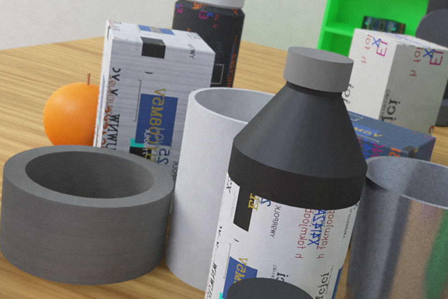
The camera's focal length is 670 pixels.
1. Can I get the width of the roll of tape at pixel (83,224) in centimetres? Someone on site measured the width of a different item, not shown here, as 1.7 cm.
9.4
